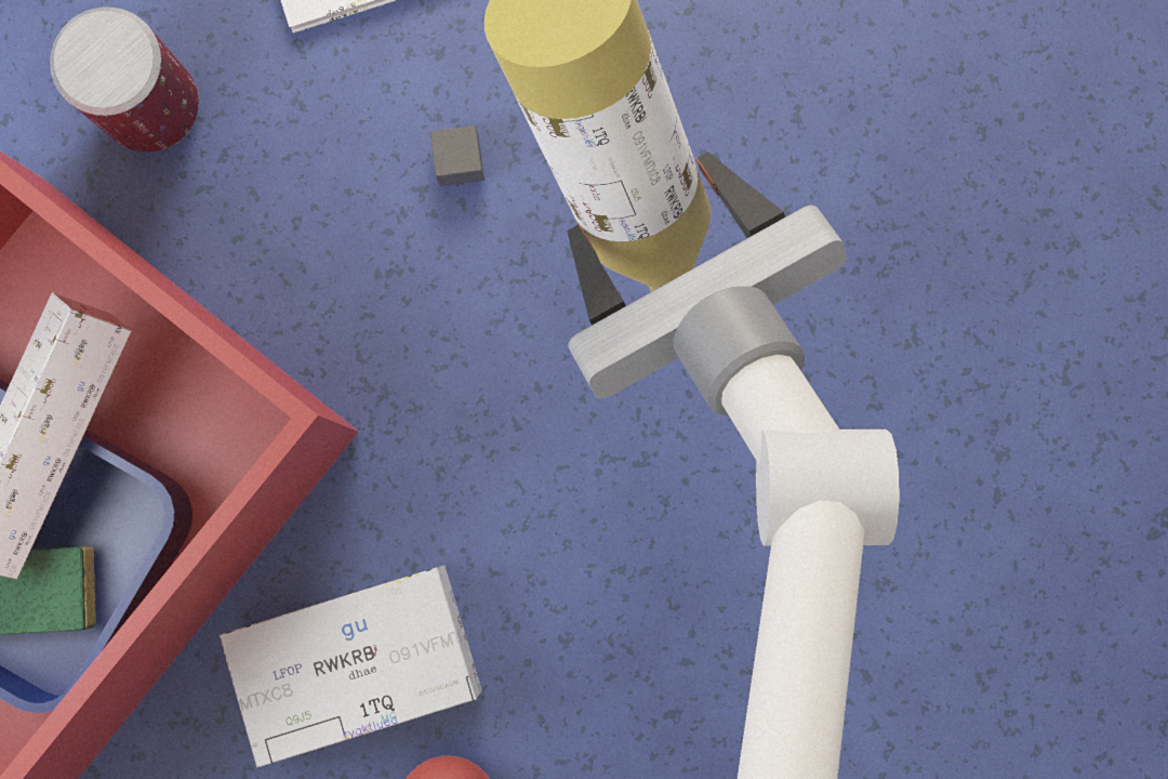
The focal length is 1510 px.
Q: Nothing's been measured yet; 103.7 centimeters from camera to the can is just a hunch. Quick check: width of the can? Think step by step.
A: Depth ≈ 100.5 cm
Edge pixels: (87, 118), (162, 43)
Size in pixels = √((162 − 87)² + (118 − 43)²) = 106 px
True size = depth × size in pixels / focal length = 100.5 × 106 / 1510 = 7.1 cm
